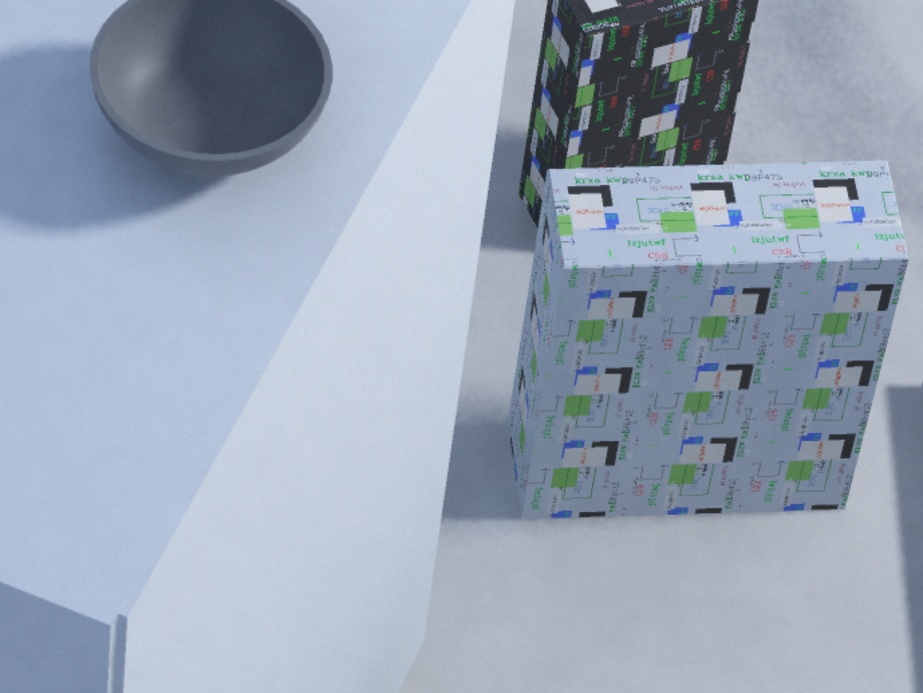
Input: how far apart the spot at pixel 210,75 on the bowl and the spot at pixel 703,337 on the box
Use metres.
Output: approximately 0.48 m
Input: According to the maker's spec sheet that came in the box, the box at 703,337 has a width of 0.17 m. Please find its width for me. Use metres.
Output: 0.17 m
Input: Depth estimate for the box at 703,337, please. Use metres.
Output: approximately 2.12 m
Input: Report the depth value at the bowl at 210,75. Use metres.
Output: approximately 1.72 m
